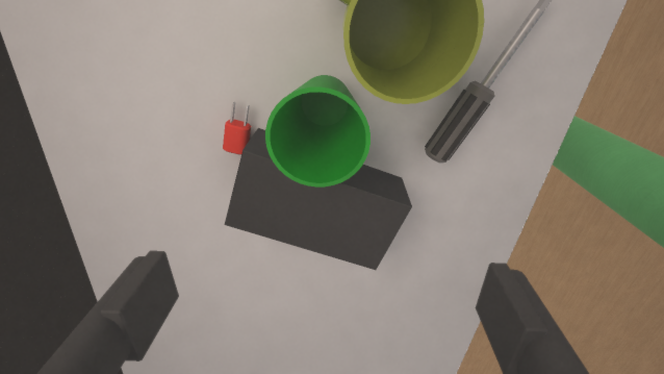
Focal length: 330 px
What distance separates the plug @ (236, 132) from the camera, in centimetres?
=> ~30 centimeters
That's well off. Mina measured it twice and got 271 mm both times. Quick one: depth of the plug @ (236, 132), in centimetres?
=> 27.1 centimeters
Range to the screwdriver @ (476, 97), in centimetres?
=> ~24.7 centimeters
